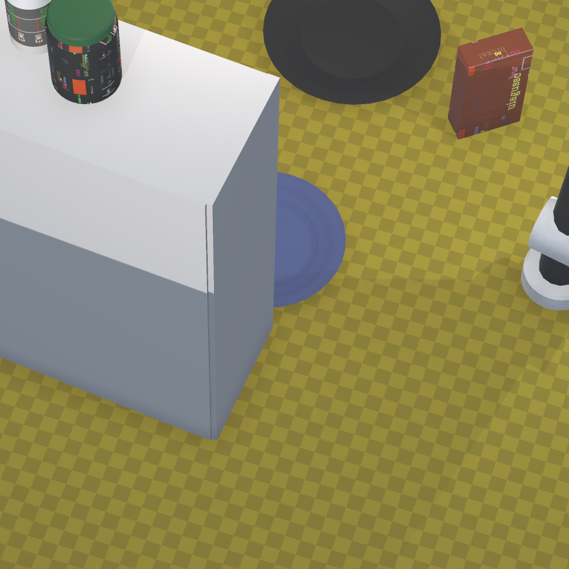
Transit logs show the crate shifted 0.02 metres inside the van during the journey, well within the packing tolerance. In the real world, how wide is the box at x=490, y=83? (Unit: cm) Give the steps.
Distance ≈ 303.4 cm
Endpoints: (453, 78), (526, 88)
Span in the image = √((526 − 453)² + (88 − 78)²) = 74 px
Focal length ≈ 2220 px
Physical span = distance × span in the image ÷ focal length = 303.4 × 74 ÷ 2220 = 10.1 cm
